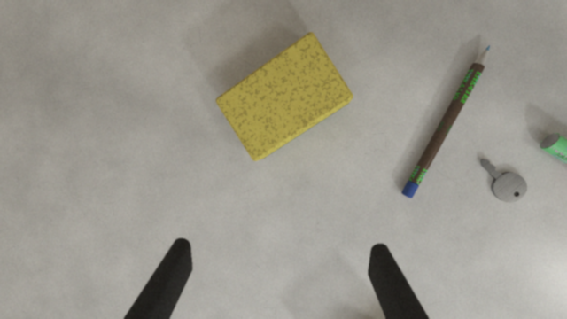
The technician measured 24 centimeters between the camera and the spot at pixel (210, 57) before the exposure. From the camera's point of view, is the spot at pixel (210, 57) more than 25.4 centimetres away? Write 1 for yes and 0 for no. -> 0
